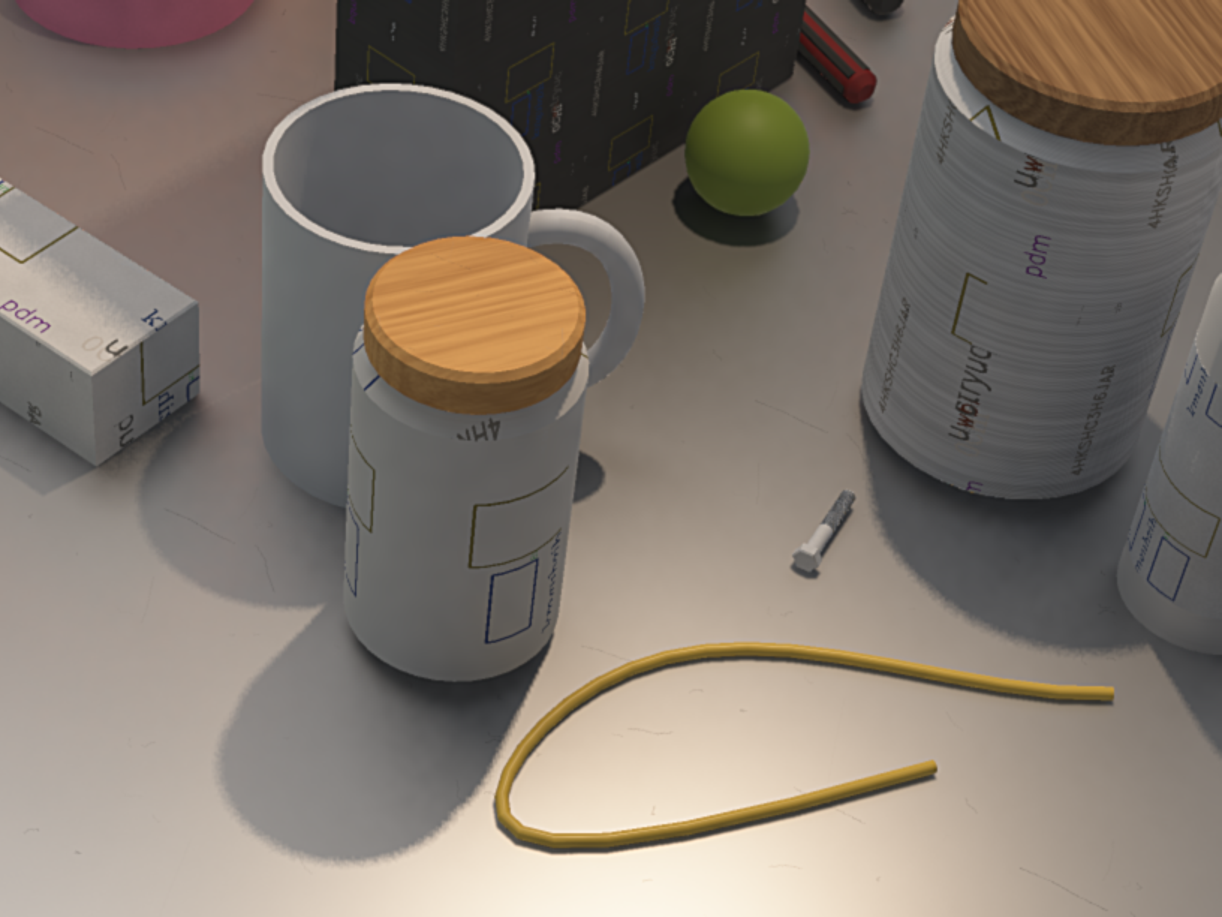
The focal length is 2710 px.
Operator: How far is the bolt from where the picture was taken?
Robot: Roughly 82.7 cm.
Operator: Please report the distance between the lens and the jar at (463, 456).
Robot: Around 71.3 cm.
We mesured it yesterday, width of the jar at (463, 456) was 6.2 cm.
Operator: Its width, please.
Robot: It's 6.2 cm, as stated.
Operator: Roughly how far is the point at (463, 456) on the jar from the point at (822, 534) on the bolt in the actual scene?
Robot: 15.9 cm
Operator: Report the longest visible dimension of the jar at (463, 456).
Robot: 12.8 cm end to end.
